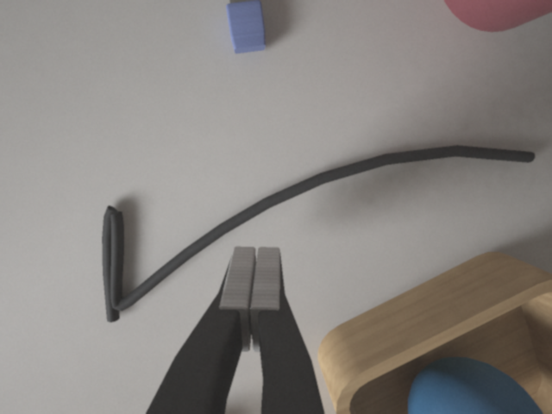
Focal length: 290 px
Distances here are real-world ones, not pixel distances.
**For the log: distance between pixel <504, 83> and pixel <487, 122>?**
0.021 meters.

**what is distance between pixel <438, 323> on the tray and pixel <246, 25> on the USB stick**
0.172 meters.

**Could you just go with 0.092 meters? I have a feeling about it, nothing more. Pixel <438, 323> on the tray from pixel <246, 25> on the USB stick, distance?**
0.172 meters.

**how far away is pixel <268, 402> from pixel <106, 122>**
0.138 meters.

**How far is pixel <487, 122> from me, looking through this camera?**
0.161 meters.

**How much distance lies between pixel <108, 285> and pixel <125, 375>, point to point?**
0.062 meters.

